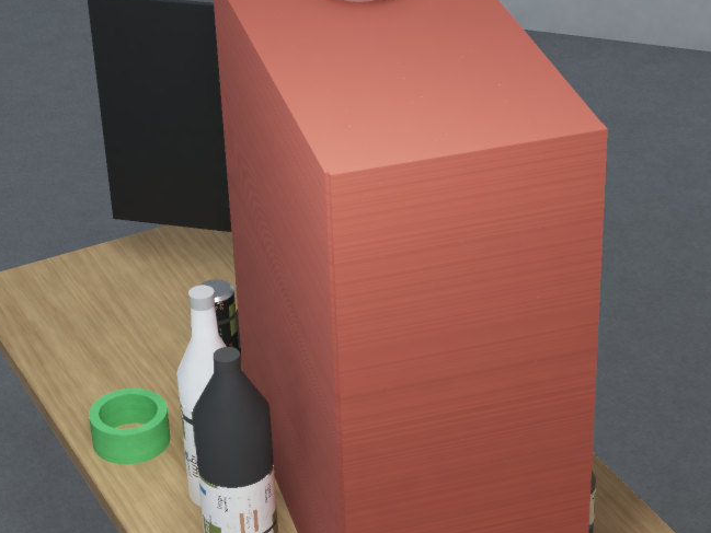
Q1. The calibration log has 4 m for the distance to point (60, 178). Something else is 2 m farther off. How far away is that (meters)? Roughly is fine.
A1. That comes to 6 m.

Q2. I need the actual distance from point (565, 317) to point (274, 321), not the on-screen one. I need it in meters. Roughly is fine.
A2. It comes to 0.3 m.

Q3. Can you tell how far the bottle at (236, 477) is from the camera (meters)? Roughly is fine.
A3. That's 1.8 m.

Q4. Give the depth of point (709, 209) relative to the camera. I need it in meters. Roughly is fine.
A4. The depth is 3.8 m.

